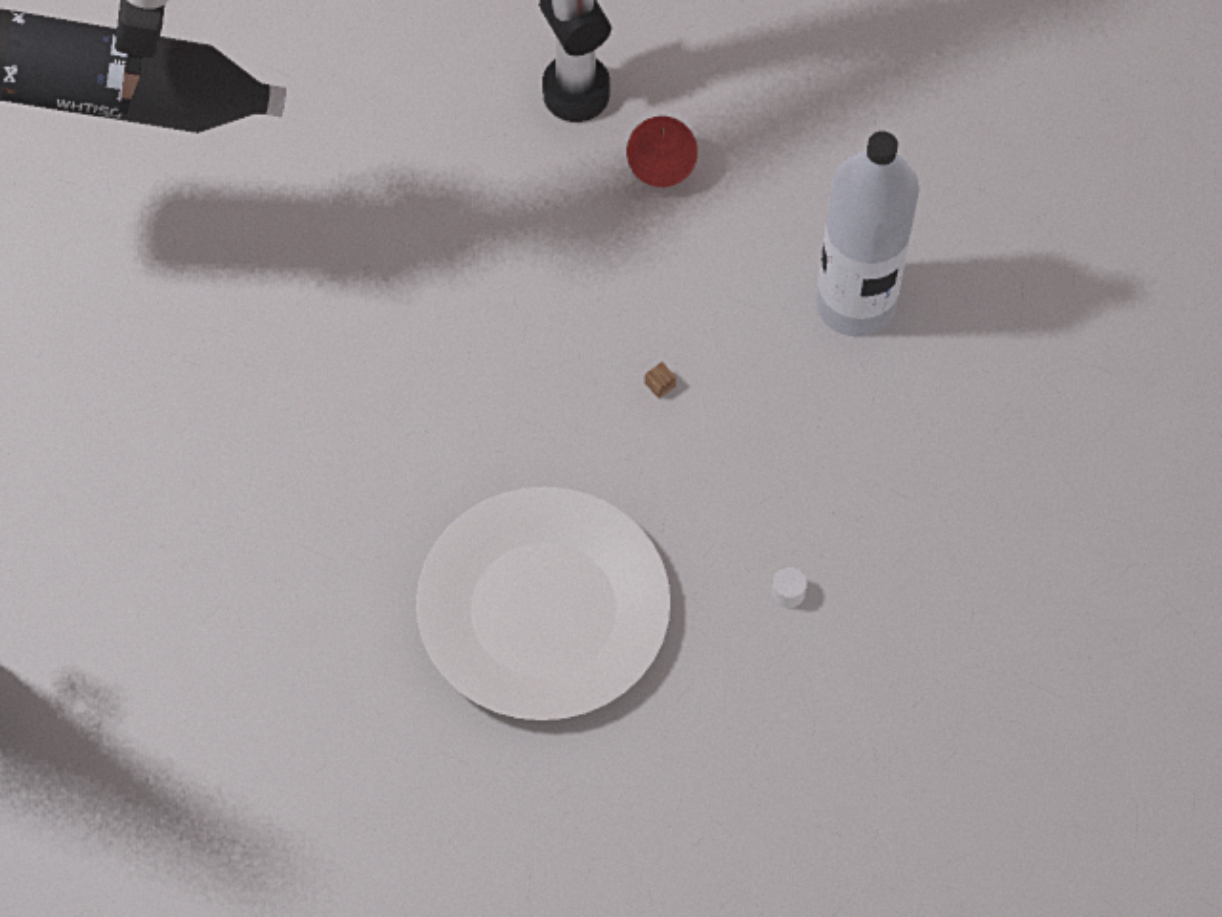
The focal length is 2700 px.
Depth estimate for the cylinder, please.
about 2.75 m
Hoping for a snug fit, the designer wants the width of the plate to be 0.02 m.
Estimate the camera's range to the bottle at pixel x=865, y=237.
about 2.73 m
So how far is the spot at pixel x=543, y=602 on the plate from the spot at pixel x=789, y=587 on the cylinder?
about 0.25 m
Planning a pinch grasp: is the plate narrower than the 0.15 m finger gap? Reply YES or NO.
NO
